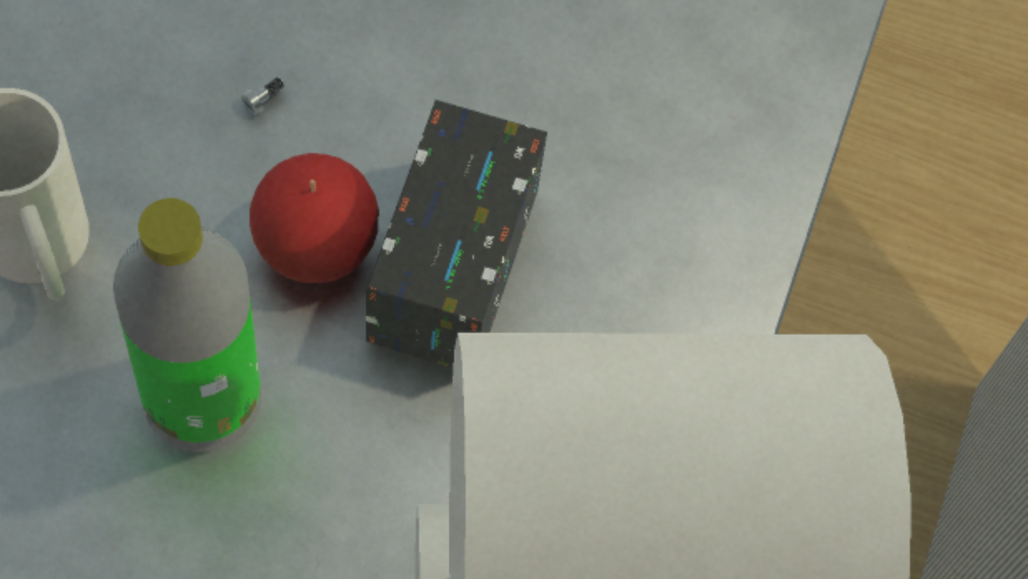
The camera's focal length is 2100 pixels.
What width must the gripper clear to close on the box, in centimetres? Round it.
approx. 7cm
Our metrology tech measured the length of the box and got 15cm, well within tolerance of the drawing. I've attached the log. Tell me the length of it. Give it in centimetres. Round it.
15cm
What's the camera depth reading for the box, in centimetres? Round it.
approx. 123cm
